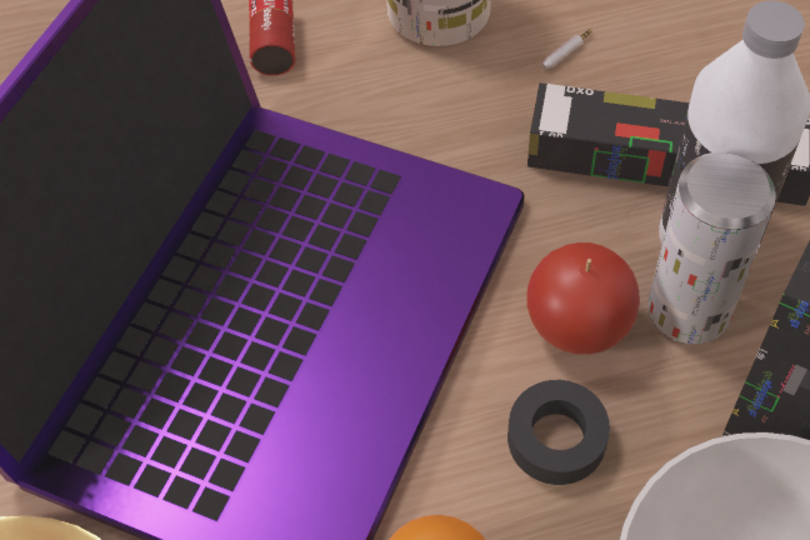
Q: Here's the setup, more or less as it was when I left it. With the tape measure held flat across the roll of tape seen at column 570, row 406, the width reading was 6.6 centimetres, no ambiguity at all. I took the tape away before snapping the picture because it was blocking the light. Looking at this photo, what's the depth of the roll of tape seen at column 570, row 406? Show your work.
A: Real size ≈ 6.6 cm (your figure)
Opposite edges: (508, 432), (609, 432)
Size in the image = 609 - 508 = 101 px
Focal length ≈ 1180 px
Depth = focal length * real size / size in the image = 1180 * 6.6 / 101 = 77.1 cm
